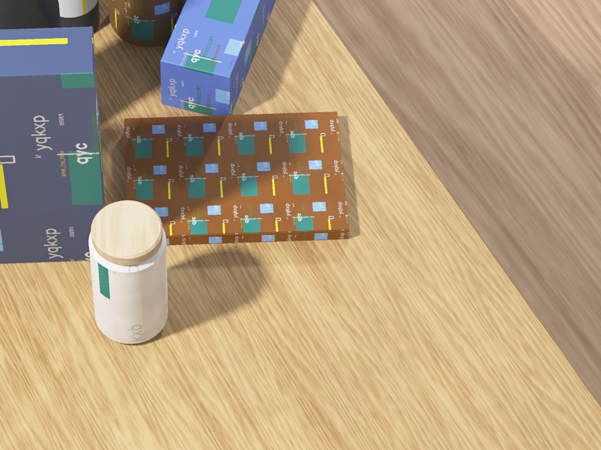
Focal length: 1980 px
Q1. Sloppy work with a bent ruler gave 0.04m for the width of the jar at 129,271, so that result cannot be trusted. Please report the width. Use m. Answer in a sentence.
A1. It measures about 0.07m.

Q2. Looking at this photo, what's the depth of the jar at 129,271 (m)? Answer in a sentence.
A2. The camera is 1.79m from the jar at 129,271.

